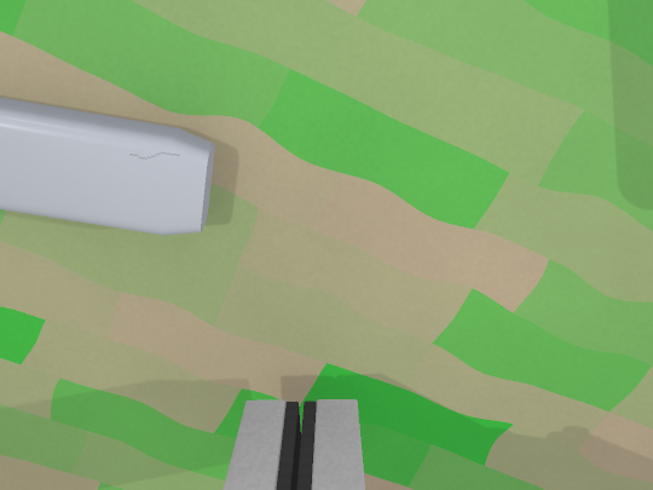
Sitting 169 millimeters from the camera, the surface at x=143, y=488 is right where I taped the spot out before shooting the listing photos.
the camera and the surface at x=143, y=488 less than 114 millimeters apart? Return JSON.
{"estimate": false}
